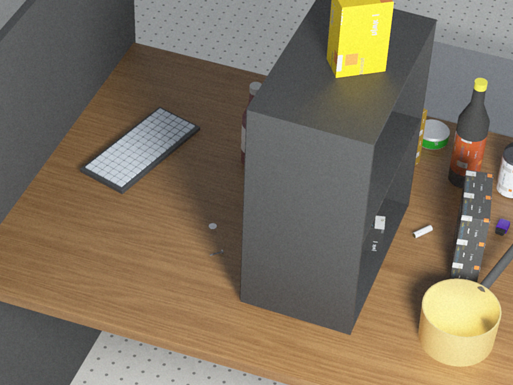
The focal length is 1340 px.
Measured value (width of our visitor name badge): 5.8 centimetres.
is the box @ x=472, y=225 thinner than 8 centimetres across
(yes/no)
yes
